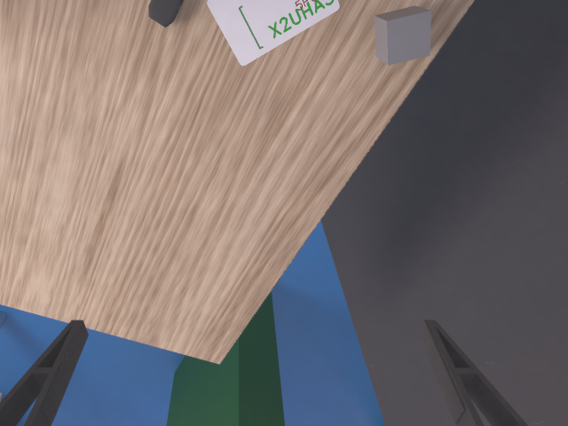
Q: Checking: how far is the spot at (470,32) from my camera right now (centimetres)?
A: 77.5
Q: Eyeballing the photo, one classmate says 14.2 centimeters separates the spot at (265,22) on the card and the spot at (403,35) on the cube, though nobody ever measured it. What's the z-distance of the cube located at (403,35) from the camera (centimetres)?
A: 28.6
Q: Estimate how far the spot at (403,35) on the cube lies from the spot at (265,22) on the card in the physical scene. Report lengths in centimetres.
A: 10.1
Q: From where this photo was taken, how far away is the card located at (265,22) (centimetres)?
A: 29.7
